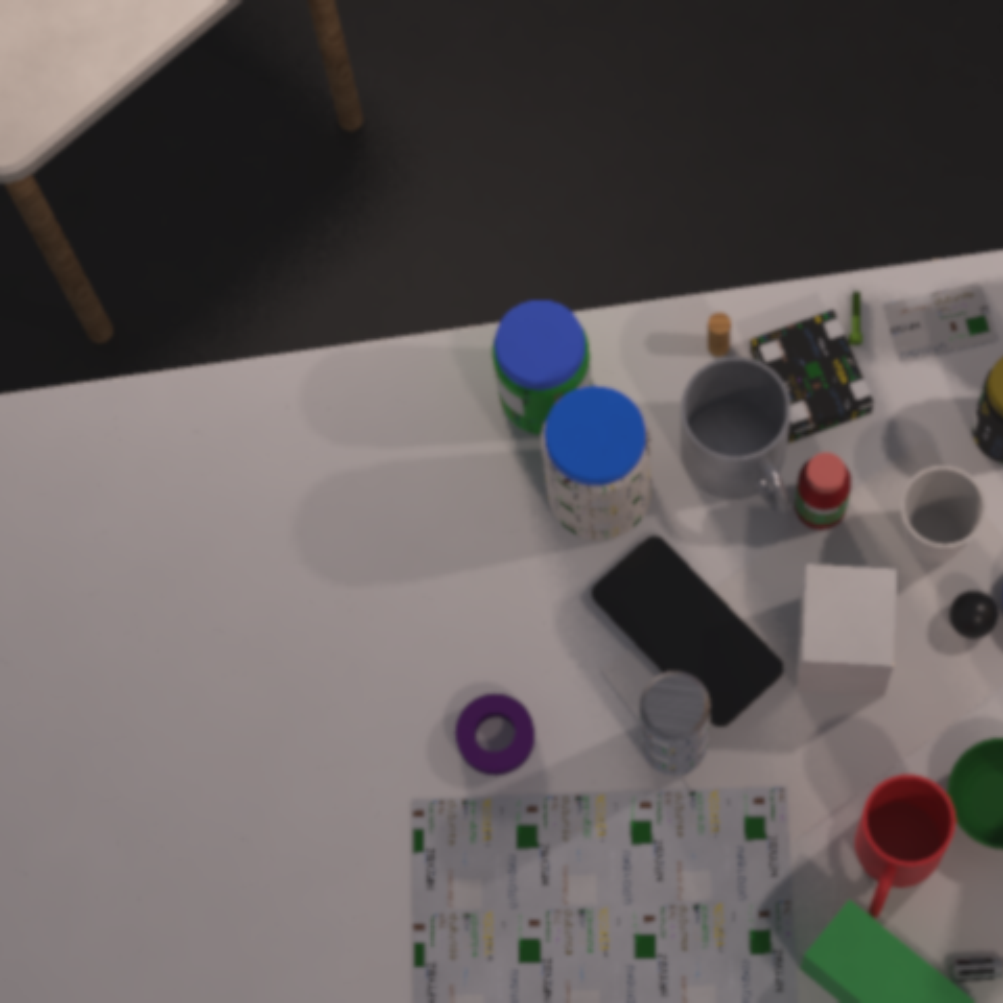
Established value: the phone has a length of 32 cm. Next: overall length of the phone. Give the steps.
Actual size ≈ 32.0 cm (as stated)
Answer: 32.0 cm
